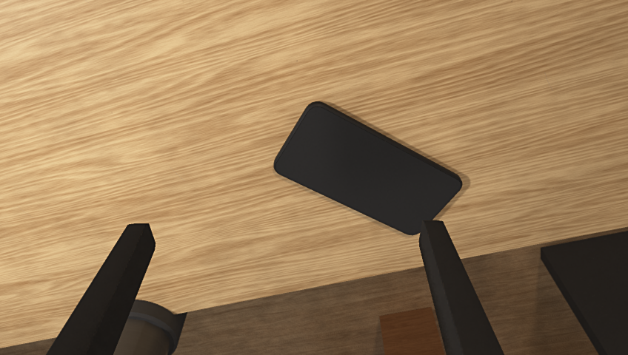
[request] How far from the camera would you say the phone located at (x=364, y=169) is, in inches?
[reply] 14.8
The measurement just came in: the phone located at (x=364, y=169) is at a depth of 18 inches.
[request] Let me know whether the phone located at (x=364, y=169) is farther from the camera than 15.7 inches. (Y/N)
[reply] Y
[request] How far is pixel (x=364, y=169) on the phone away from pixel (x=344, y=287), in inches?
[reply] 63.2
